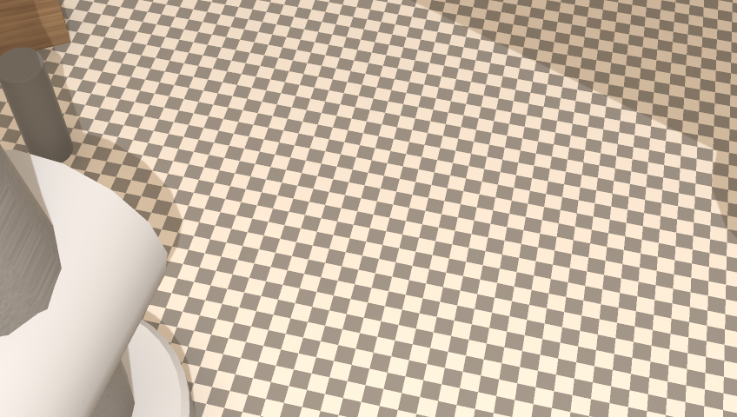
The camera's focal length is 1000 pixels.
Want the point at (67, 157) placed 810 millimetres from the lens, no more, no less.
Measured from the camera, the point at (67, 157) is 672 millimetres away.
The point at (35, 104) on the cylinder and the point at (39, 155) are 50 millimetres apart.
